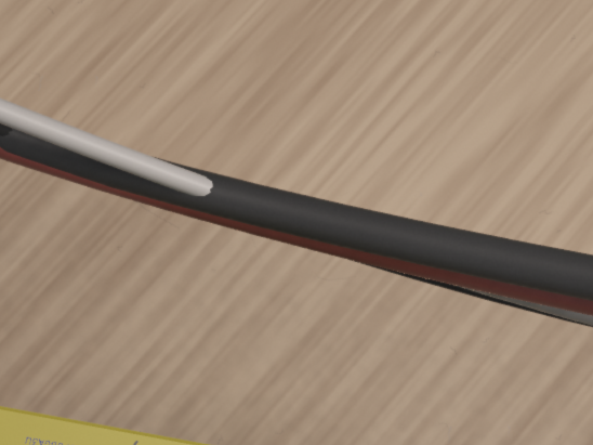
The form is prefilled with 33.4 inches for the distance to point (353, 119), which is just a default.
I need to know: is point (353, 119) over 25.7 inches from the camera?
nope
